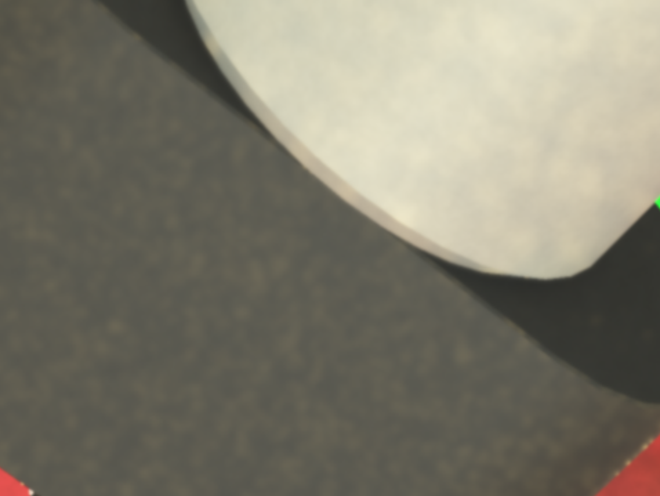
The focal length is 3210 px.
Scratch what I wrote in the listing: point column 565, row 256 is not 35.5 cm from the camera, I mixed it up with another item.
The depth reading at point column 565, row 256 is 30.5 cm.
